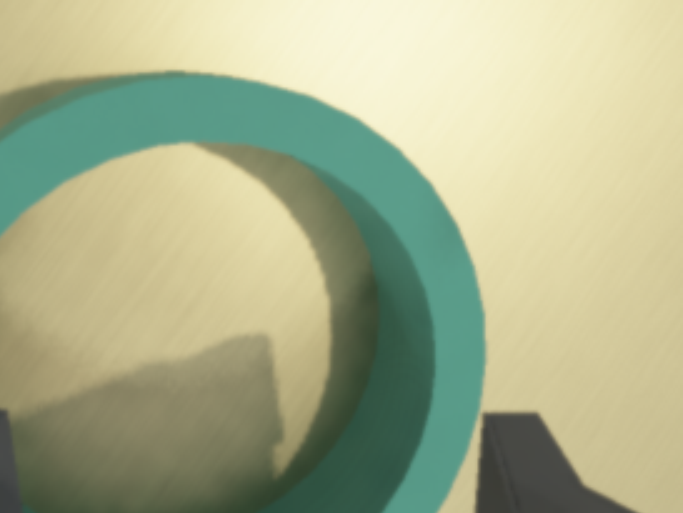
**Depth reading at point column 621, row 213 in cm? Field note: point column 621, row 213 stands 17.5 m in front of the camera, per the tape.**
I think there's been a mix-up: it looks like 17.5 cm, not 17.5 m.

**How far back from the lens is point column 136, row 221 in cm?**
14.1 cm, roughly.

